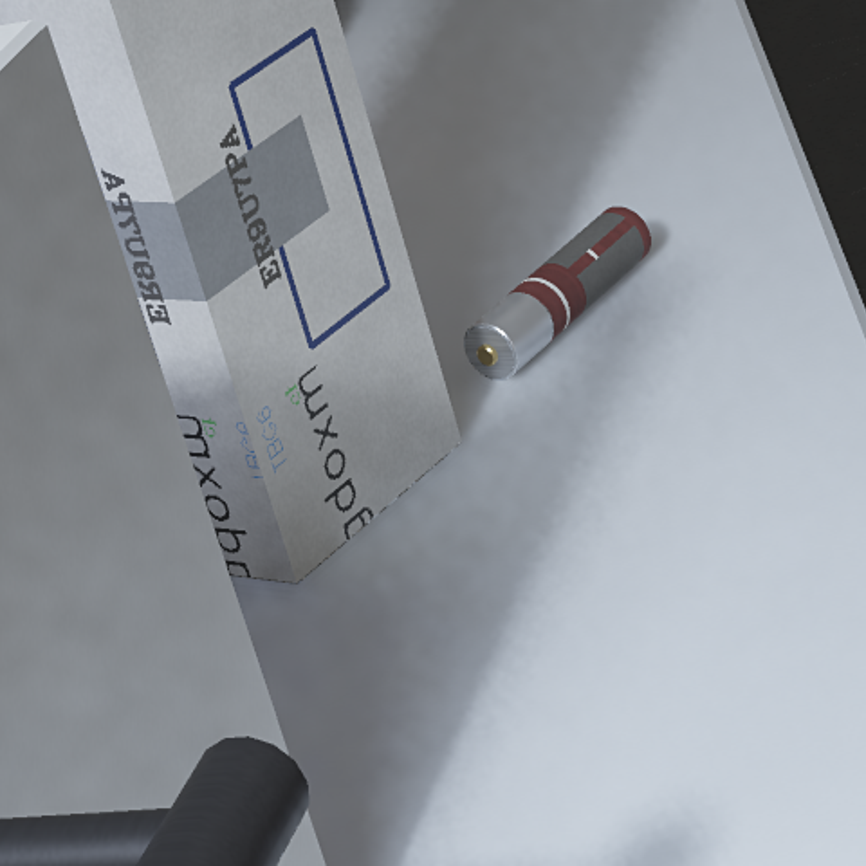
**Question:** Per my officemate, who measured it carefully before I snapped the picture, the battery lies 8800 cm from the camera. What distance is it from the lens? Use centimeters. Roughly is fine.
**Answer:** That 8800 cm doesn't fit this picture. I'd estimate 53 cm.

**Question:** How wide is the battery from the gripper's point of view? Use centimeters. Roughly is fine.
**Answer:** 1 cm

